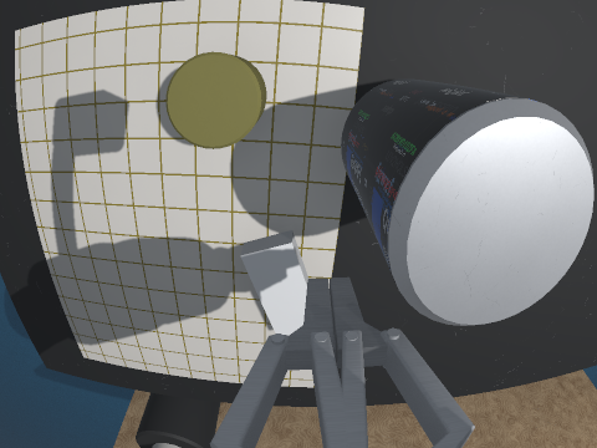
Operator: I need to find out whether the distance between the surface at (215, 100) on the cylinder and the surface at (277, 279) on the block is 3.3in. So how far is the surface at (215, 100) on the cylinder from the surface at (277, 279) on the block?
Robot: 4.3in
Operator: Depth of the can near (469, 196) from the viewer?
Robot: 3in
